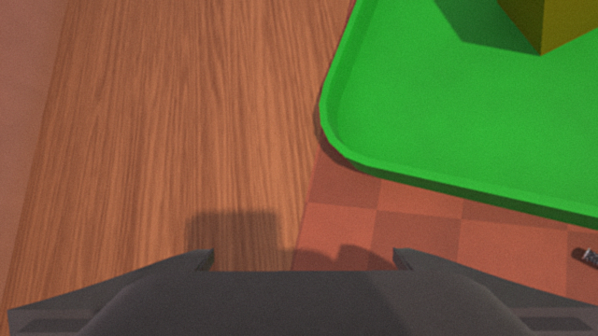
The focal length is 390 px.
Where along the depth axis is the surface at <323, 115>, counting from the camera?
24 cm

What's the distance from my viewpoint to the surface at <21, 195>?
45.1 cm

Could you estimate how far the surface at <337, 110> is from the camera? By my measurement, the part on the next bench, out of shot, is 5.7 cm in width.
25.8 cm

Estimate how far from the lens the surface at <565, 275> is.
17.4 cm

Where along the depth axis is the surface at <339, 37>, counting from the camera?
28.4 cm

